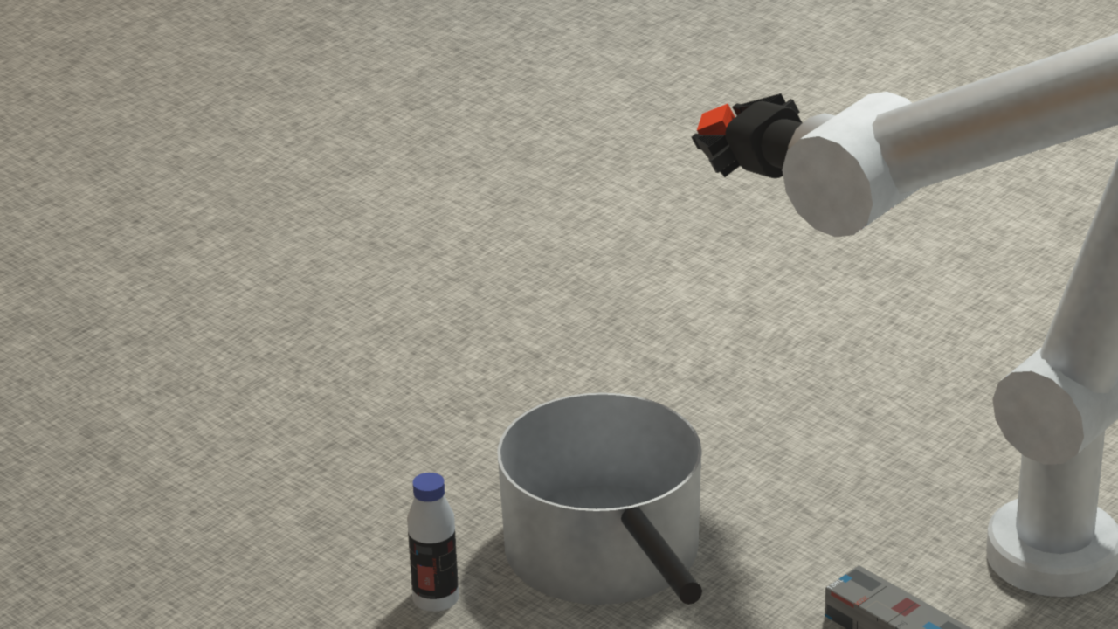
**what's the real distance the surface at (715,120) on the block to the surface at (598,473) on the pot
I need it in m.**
0.38 m.

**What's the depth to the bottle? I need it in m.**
2.54 m.

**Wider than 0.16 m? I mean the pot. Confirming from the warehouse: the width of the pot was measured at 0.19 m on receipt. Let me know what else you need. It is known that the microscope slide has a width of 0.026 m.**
Yes.

